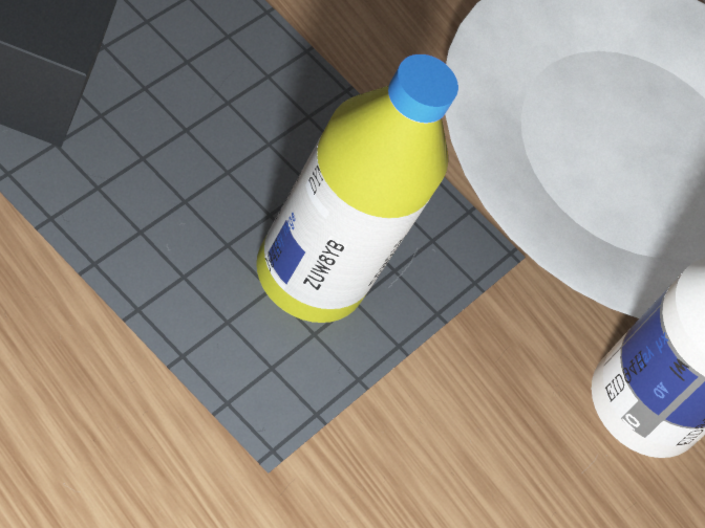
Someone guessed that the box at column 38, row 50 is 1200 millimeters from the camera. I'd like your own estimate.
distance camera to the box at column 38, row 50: 925 millimeters.
